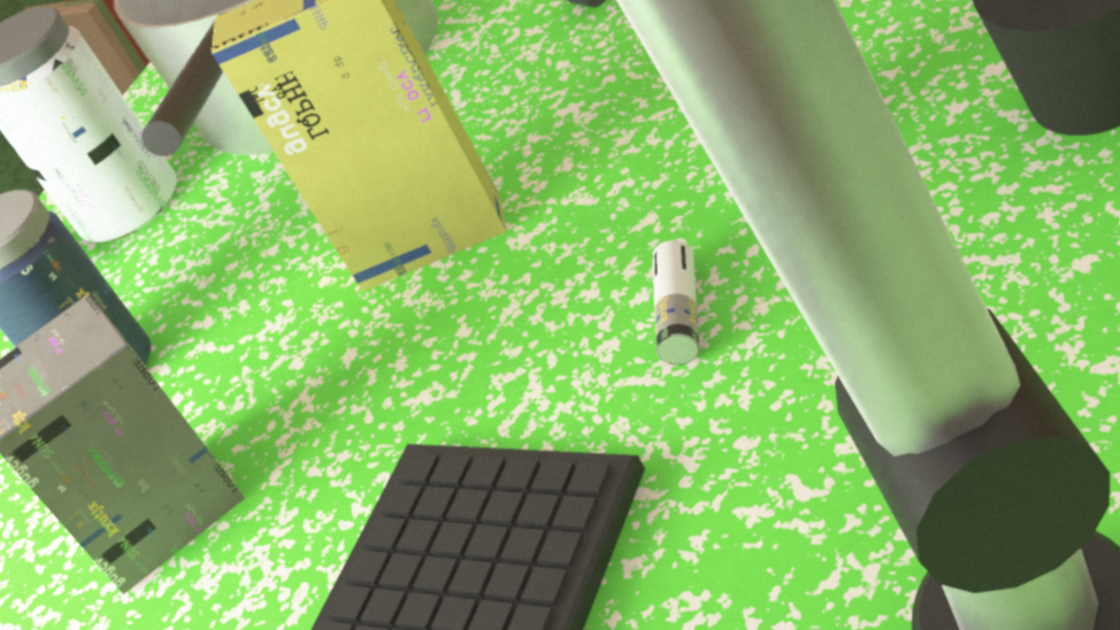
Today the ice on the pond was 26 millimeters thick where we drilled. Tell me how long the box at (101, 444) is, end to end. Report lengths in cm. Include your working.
Depth ≈ 79.5 cm
Opposite edges: (21, 343), (179, 550)
Span in the image = √((179 - 21)² + (550 - 343)²) = 260 px
Focal length ≈ 1580 px
True span = depth × span in the image / focal length = 79.5 × 260 / 1580 = 13.1 cm
